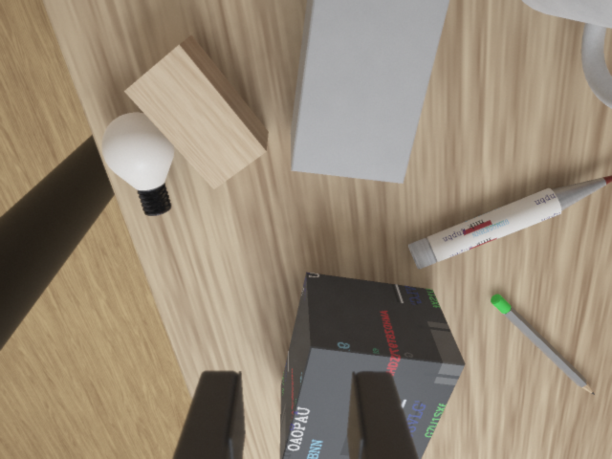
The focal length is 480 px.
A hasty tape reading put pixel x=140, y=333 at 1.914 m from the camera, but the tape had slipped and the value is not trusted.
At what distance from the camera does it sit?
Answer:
roughly 1.467 m
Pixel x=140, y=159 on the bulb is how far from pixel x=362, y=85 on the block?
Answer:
roughly 0.121 m
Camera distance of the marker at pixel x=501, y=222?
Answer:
roughly 0.302 m
